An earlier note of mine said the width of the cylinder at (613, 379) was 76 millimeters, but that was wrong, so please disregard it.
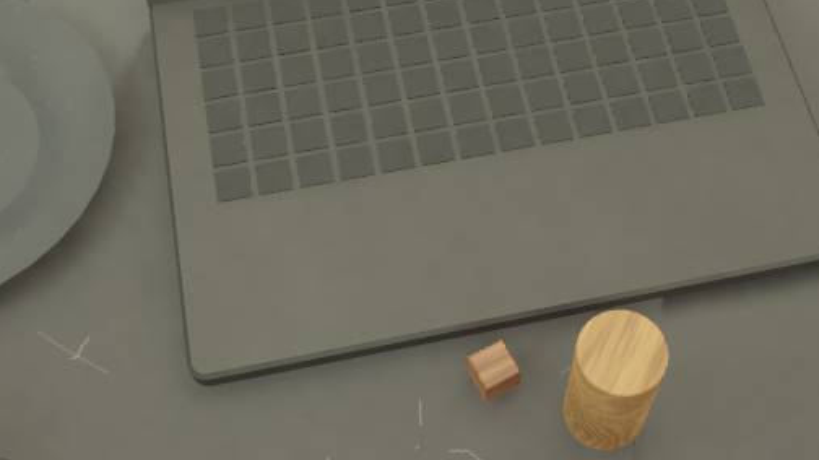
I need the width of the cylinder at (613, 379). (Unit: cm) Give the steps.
Depth ≈ 44.5 cm
Edges: (573, 366), (655, 394)
Span in the image = sqrt((655 - 573)^2 + (394 - 366)^2) = 87 px
Focal length ≈ 1180 px
Real span = depth * span in the image / focal length = 44.5 * 87 / 1180 = 3.3 cm
